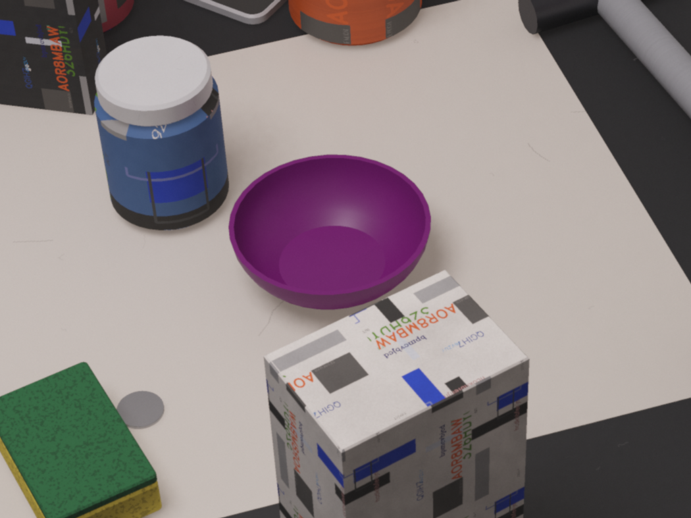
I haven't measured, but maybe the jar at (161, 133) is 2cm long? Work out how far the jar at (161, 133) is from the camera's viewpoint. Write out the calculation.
Physical size ≈ 11.2 cm
Edge pixels: (149, 37), (172, 230)
Size in pixels = sqrt((172 - 149)^2 + (230 - 37)^2) = 194 px
Focal length ≈ 1920 px
Distance from the camera = focal length * physical size / size in pixels = 1920 * 11.2 / 194 = 110.8 cm
